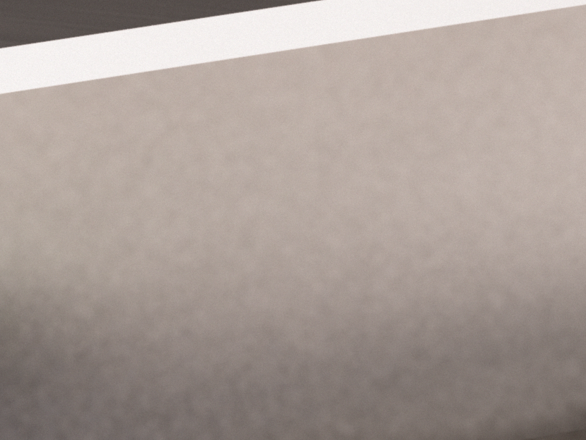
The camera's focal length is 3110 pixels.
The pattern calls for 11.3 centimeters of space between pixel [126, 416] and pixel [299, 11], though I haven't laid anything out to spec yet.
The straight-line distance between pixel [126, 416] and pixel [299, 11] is 15.2 centimeters.
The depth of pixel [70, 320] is 45.1 centimeters.
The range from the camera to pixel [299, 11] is 36.9 centimeters.
